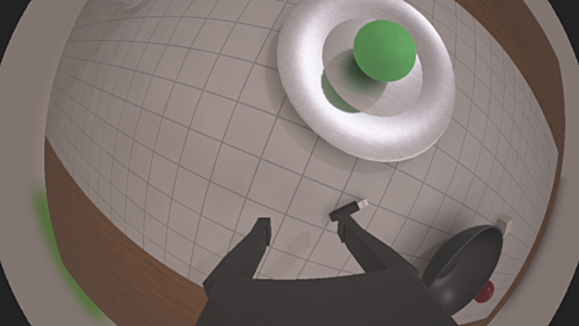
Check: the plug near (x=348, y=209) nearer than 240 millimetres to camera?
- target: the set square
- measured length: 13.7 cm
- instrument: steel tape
Yes
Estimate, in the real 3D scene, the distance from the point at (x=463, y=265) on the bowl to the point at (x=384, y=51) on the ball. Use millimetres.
370 millimetres
